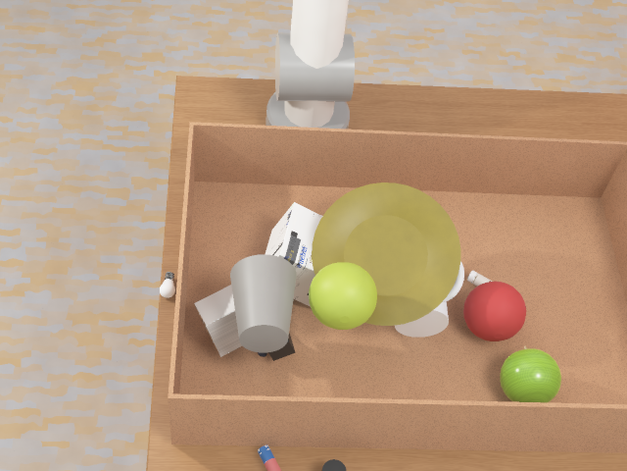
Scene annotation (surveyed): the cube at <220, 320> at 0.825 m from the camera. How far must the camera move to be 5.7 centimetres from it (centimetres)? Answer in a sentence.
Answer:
Going by the figure you gave, it's 76.8 centimetres.
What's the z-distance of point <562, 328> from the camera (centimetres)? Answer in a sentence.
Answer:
In camera coordinates, point <562, 328> has a depth of 91 centimetres.
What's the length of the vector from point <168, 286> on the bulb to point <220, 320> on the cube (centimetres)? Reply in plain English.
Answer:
Straight-line distance, point <168, 286> on the bulb to point <220, 320> on the cube: 8.6 centimetres.
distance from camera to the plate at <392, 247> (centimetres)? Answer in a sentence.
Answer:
The plate at <392, 247> has a depth from the camera of 86.4 centimetres.
